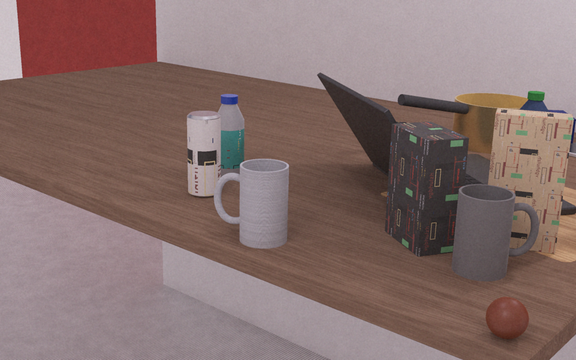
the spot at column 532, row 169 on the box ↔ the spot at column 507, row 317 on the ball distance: 29.1 cm
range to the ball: 76 cm
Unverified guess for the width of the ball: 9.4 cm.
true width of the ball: 4.2 cm
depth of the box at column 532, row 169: 98.5 cm
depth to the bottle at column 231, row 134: 129 cm
